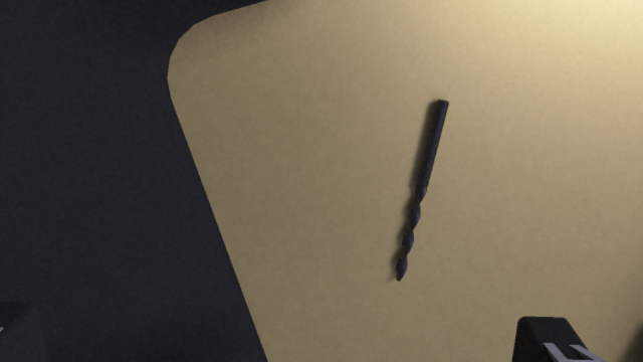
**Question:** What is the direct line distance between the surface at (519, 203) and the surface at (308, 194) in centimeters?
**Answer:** 6.5 cm

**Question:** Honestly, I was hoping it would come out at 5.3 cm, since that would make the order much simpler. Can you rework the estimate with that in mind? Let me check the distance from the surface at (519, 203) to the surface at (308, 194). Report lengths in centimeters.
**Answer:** 6.5 cm

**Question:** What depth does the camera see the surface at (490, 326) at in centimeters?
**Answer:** 18.1 cm

